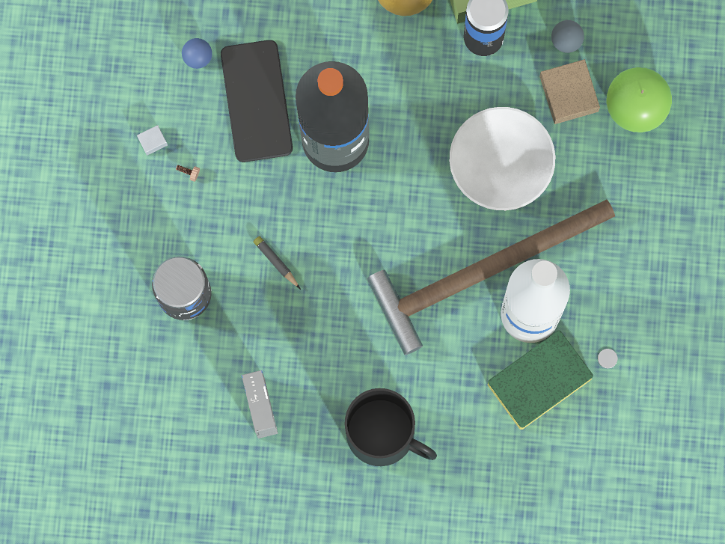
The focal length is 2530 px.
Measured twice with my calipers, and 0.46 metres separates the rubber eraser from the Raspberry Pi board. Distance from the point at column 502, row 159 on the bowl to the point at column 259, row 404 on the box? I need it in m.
0.46
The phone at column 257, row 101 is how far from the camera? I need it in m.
3.3
